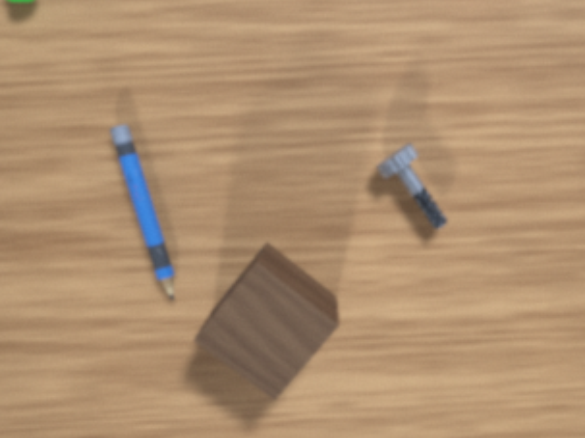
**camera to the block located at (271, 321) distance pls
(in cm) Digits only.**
24.5

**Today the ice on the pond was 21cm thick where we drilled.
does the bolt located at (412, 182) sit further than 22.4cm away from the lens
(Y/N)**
Y

